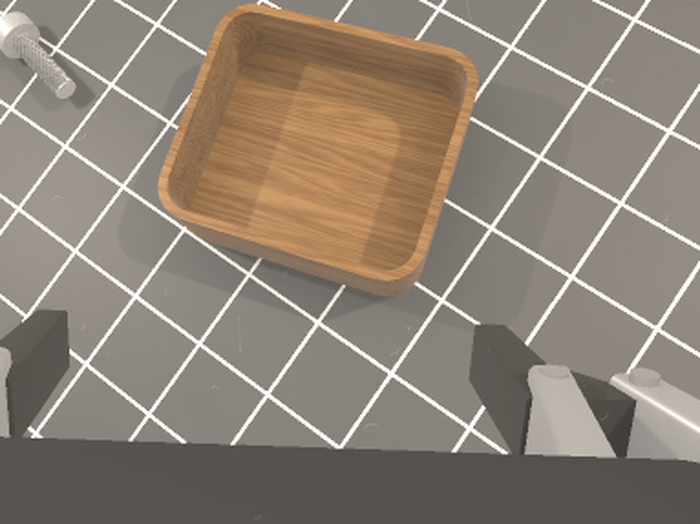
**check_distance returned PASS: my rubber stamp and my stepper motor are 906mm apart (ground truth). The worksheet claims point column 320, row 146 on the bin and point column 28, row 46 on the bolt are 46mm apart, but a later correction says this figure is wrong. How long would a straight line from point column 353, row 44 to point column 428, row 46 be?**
47mm

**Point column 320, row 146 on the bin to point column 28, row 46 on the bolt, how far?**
221mm

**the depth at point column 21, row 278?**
475mm

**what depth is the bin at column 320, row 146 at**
478mm

